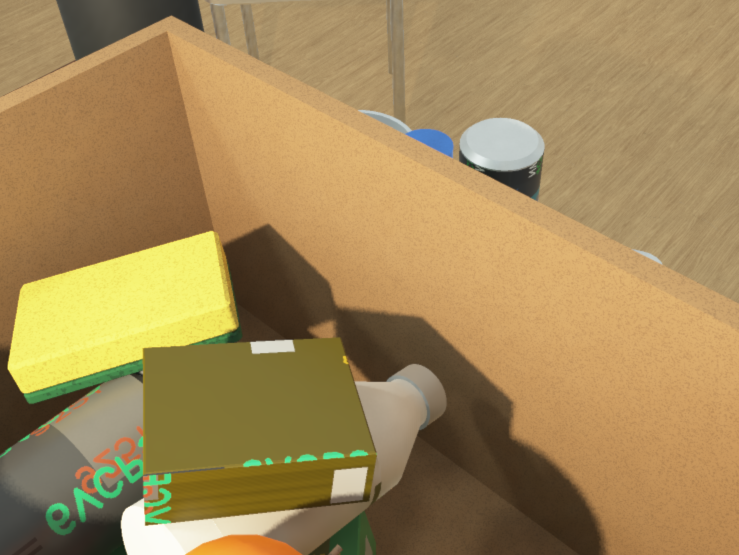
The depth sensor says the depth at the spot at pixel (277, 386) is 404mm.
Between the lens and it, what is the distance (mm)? 404mm.
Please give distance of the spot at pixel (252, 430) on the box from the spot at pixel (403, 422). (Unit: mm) 108mm.
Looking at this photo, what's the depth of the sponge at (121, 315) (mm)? 482mm.
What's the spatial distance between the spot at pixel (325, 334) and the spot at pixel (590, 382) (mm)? 247mm.
